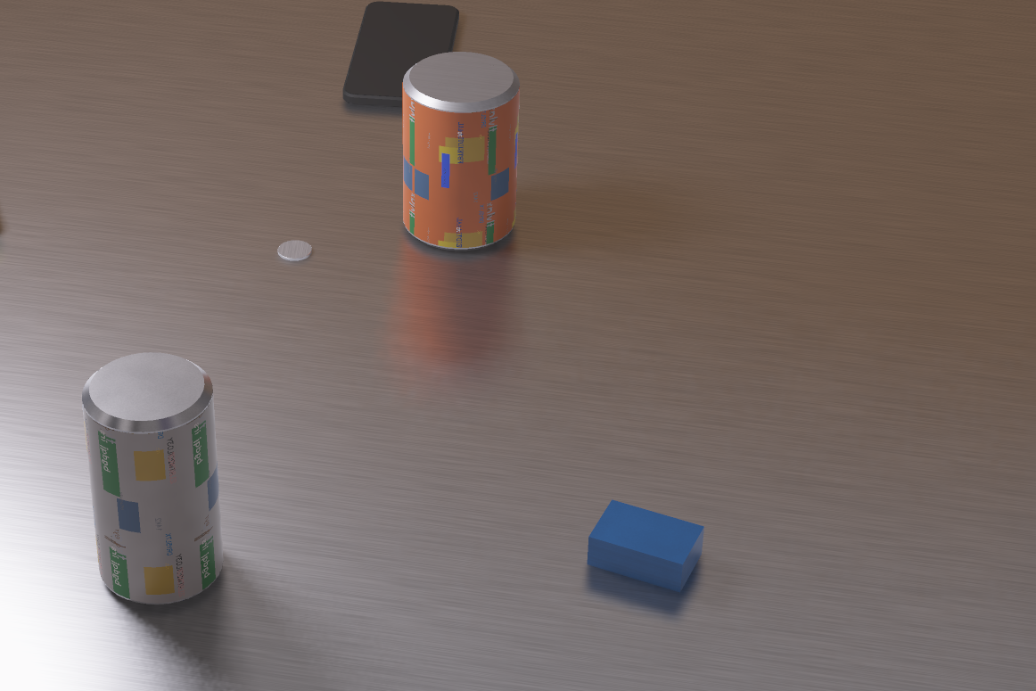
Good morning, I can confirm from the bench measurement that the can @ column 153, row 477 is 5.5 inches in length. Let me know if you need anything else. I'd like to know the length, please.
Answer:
5.5 inches
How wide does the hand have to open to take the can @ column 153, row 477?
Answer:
roughly 2.7 inches
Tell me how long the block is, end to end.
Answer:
roughly 2.4 inches
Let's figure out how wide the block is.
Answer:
roughly 1.6 inches
